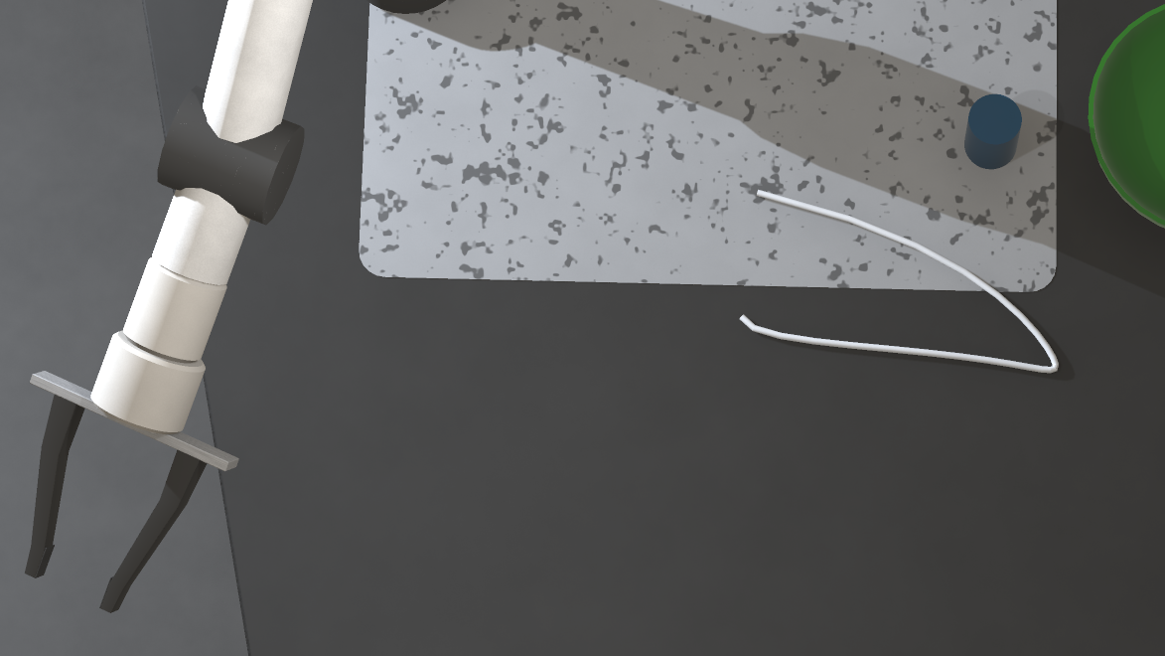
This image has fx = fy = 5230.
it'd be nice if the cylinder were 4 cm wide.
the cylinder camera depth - 318 cm
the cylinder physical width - 3 cm
